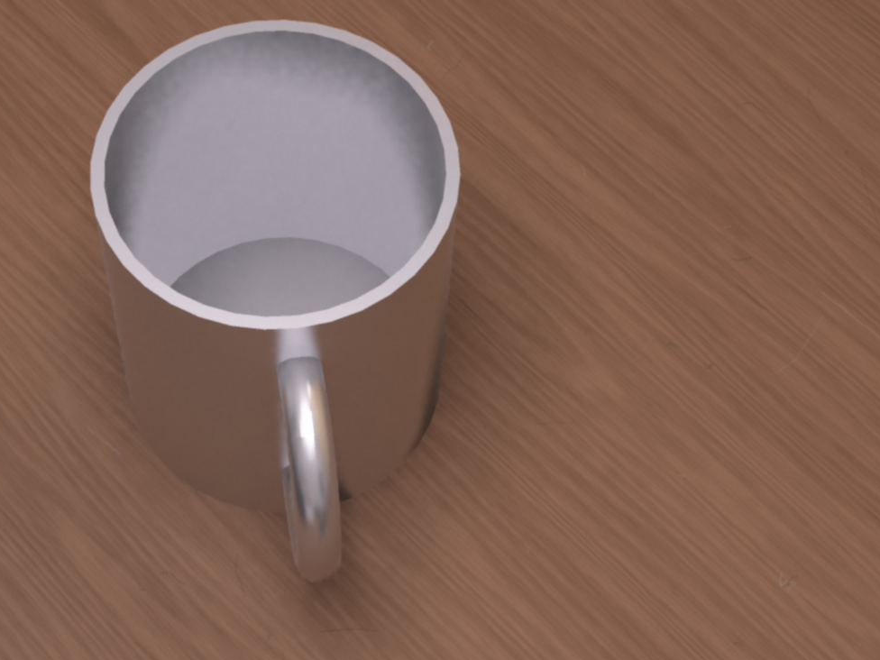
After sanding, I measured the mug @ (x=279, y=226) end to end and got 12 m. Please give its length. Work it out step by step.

12 m can't be right, so I'll go by the picture.
Depth ≈ 49.3 cm
Edges: (243, 507), (289, 21)
Size in pixels = sqrt((289 - 243)^2 + (507 - 21)^2) = 488 px
Focal length ≈ 2100 px
Physical size = depth * size in pixels / focal length = 49.3 * 488 / 2100 = 11.5 cm
